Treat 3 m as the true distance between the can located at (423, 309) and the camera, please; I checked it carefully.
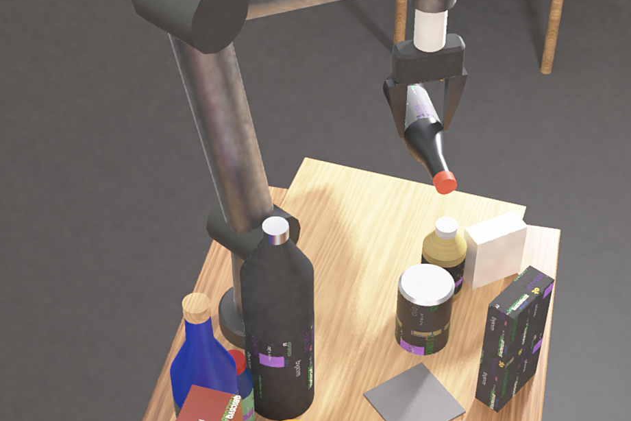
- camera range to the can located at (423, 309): 3 m
